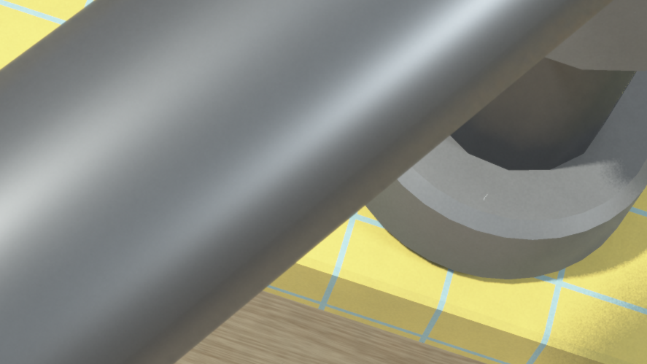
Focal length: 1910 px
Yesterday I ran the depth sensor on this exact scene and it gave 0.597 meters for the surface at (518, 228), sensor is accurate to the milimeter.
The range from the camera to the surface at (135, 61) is 0.324 meters.
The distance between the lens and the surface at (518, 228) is 0.597 meters.
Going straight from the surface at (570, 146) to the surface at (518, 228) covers 0.03 meters.
